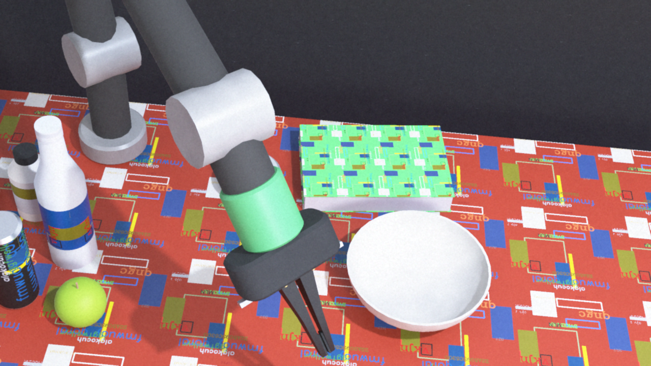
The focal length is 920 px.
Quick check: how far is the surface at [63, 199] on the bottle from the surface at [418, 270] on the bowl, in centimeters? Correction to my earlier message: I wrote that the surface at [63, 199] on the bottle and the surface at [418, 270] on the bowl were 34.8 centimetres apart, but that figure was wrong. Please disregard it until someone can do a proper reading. 46.6 centimetres.
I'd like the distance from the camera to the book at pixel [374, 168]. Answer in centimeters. 130.7 centimetres.
